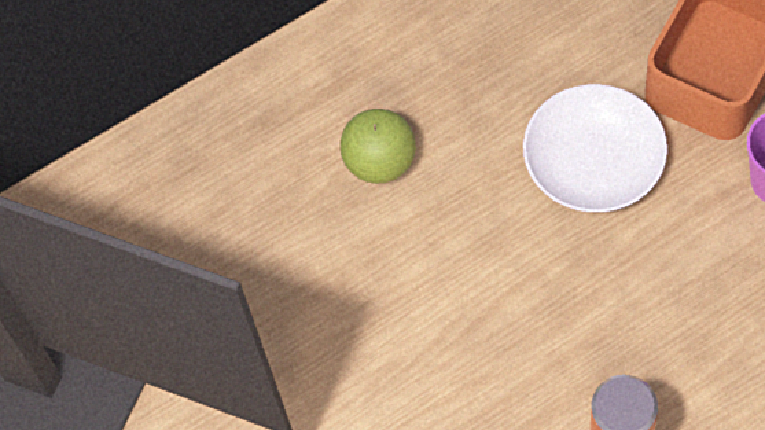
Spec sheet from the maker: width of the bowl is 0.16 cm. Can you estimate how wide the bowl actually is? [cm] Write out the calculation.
0.16 cm can't be right, so I'll go by the picture.
Depth ≈ 214.6 cm
Edge pixels: (523, 148), (665, 148)
Apparent span = 665 − 523 = 142 px
Focal length ≈ 1930 px
Actual span = depth × apparent span ÷ focal length = 214.6 × 142 ÷ 1930 = 15.8 cm
